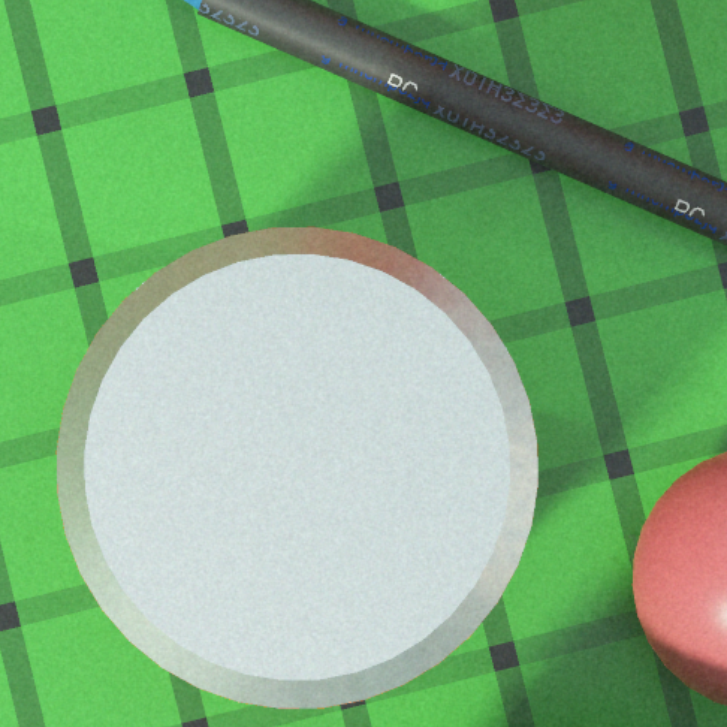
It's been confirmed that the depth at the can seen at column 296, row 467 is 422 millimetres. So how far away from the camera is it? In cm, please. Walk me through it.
Distance from the camera = 42.2 cm (from the question)
No estimate is needed, so the answer is 42.2 cm.
